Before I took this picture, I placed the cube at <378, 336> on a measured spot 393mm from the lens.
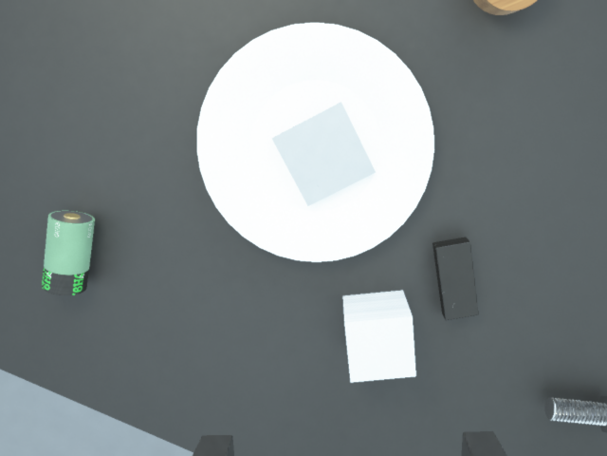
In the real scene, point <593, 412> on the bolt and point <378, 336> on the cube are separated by 213mm, point to point.
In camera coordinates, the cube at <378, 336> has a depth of 393mm.
